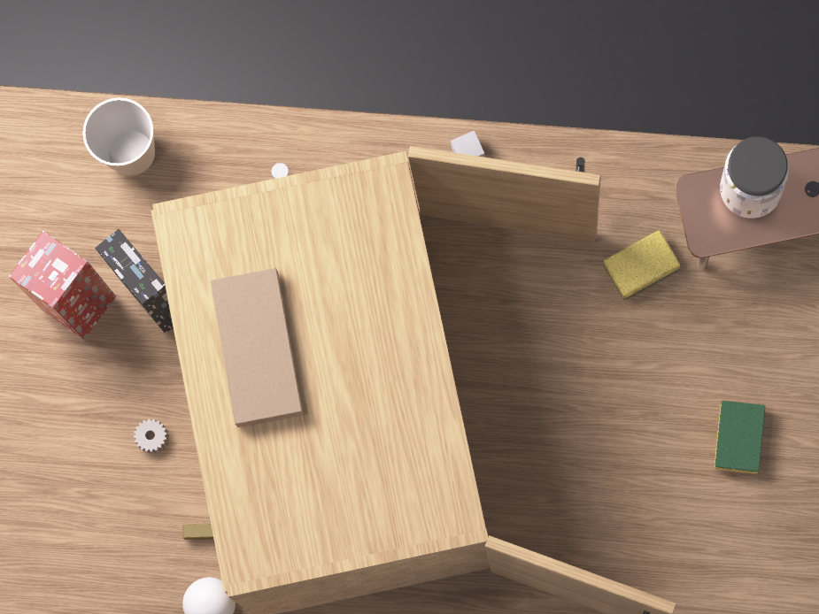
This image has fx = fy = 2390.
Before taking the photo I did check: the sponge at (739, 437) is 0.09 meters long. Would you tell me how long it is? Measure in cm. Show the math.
Physical span ≈ 9.0 cm (from the question)
There's nothing to calculate: the length is 9.0 cm.
